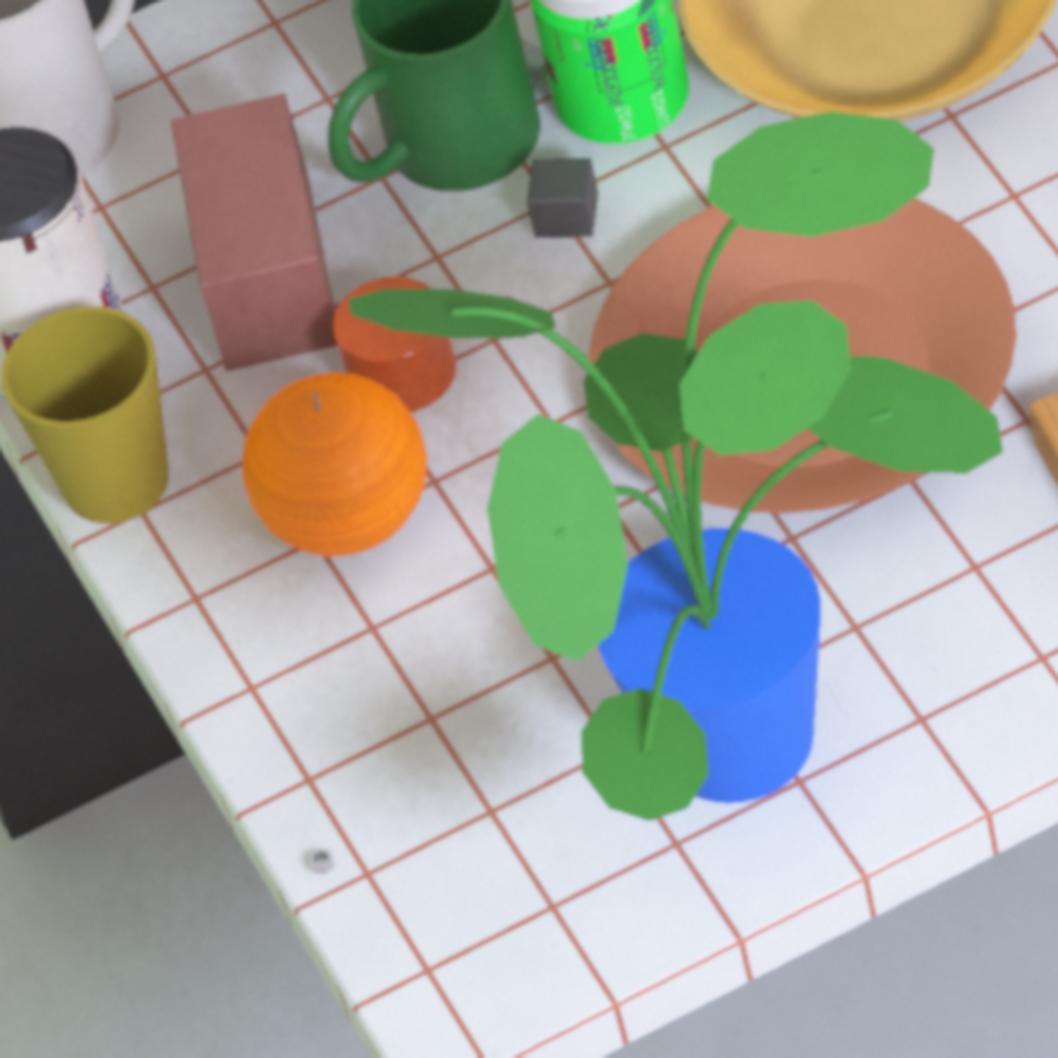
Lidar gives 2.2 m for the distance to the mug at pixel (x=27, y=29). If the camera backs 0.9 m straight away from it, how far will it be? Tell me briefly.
Going by the figure you gave, it's 3.1 m.
